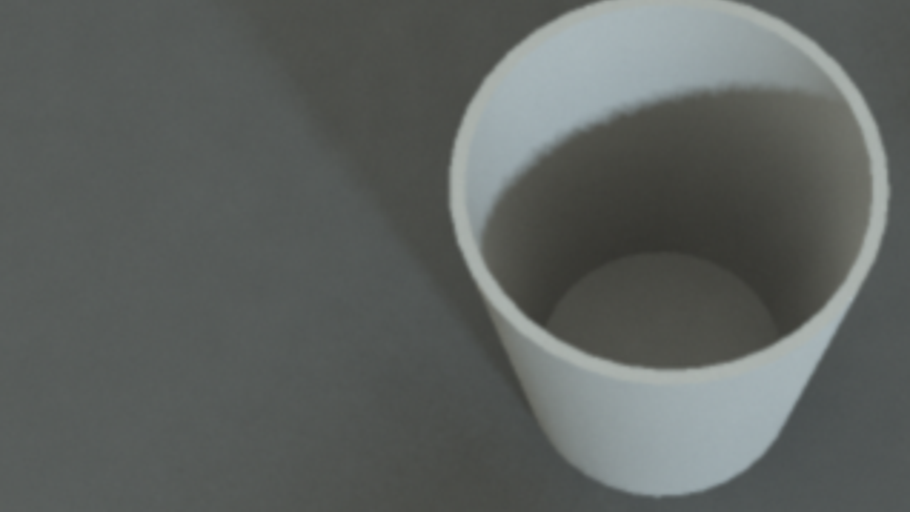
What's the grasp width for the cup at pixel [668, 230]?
Just about 8.6 cm.
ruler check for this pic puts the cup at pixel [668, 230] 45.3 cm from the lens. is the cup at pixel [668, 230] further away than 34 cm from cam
Yes.
